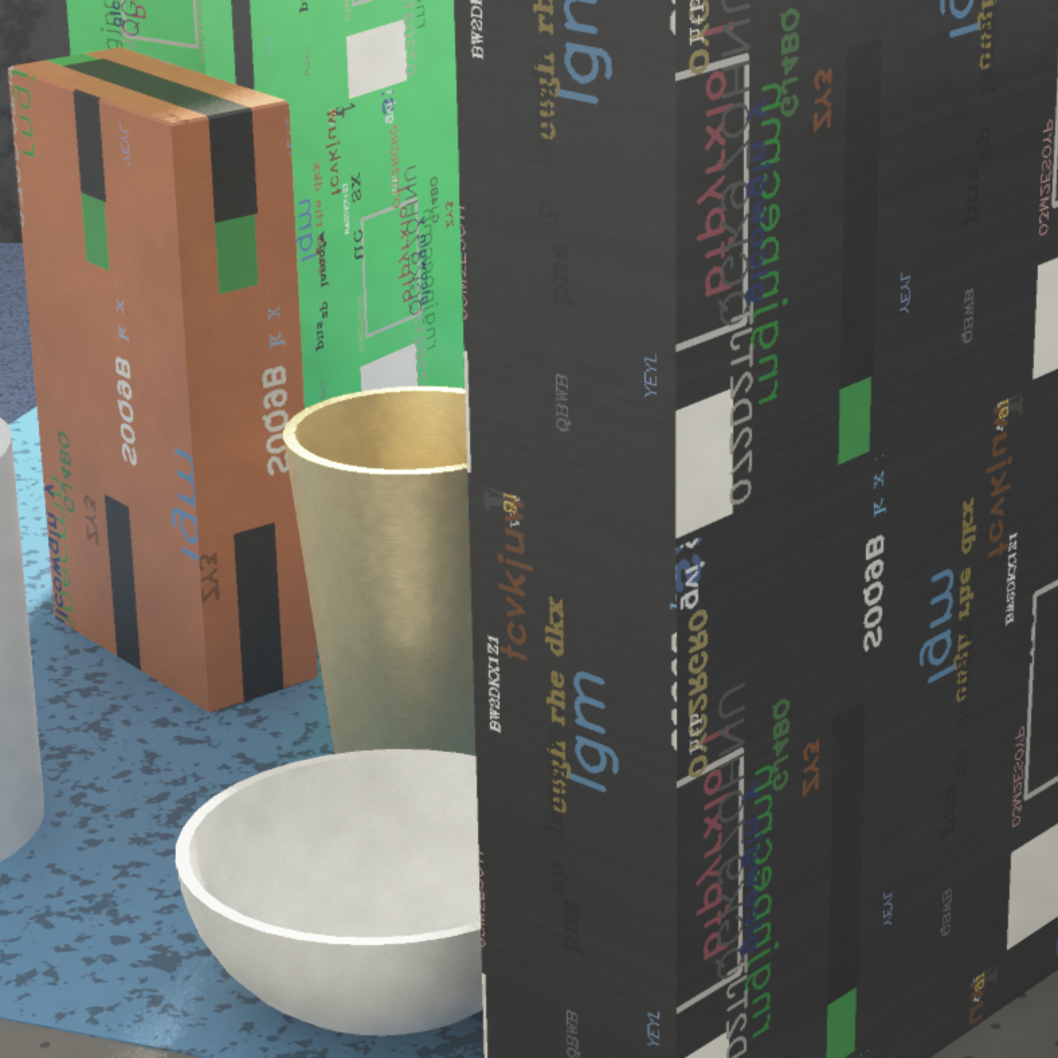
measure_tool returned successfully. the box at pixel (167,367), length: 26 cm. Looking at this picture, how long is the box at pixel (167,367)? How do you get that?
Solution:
Actual size: about 26.0 cm, as given
There's nothing to calculate: the length is 26.0 cm.
